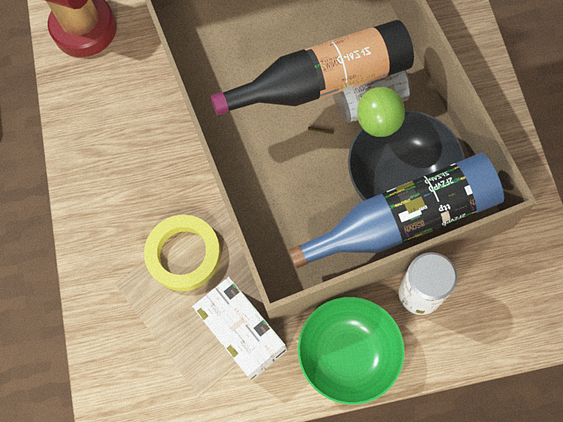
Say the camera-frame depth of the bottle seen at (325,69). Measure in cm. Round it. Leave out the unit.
100

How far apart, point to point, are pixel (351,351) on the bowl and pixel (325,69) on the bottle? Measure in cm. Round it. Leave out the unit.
41

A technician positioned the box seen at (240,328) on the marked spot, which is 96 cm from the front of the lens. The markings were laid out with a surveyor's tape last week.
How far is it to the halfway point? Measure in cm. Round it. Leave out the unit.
48

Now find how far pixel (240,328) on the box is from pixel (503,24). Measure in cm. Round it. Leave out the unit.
159

